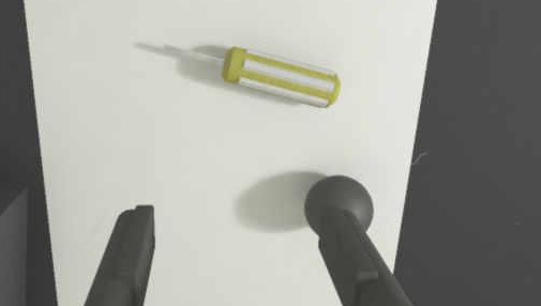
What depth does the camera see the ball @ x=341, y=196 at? Somewhere near 27 centimeters.
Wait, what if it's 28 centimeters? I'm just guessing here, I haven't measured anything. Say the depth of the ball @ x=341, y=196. I'd estimate 27 centimeters.
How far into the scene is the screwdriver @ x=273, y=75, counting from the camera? Looks like 25.3 centimeters.
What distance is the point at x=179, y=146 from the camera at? The depth is 28.5 centimeters.
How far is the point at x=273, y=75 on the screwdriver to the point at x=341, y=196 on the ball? 7.7 centimeters
